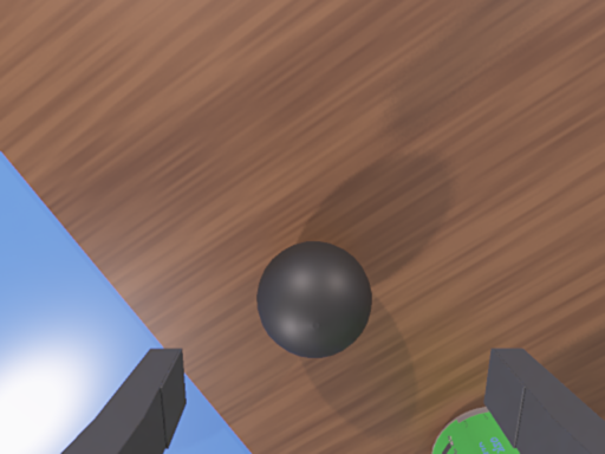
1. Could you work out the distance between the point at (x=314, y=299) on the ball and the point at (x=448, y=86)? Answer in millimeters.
Approx. 95 mm
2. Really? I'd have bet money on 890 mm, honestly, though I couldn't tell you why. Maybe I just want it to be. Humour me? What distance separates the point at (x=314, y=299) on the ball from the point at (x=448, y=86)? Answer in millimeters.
Approx. 95 mm
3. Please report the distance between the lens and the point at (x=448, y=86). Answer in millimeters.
Approx. 155 mm
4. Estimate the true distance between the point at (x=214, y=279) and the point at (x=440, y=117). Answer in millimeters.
Approx. 112 mm
